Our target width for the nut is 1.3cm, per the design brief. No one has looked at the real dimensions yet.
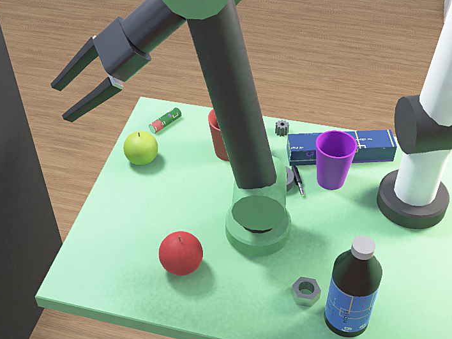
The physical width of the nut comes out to 4.4cm.
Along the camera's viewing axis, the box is 119.3cm out.
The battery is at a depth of 128.4cm.
